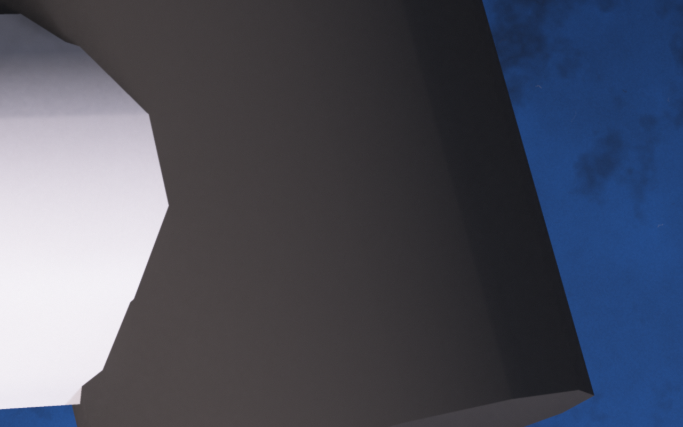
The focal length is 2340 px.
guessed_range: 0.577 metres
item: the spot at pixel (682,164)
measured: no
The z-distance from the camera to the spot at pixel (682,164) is 0.897 metres.
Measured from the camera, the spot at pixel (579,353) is 0.496 metres away.
